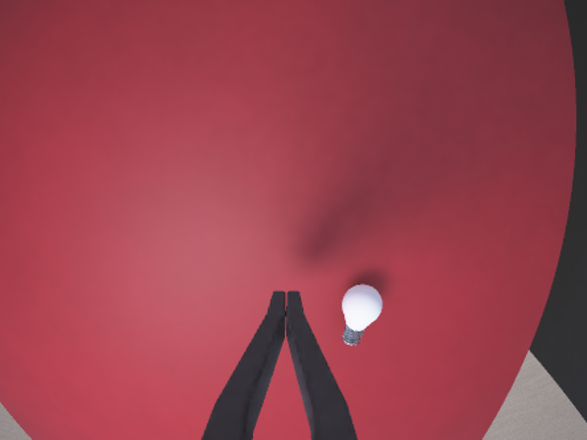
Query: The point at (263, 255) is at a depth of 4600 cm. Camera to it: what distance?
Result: It looks closer to 19.4 cm, so I'd double-check that 4600 cm.
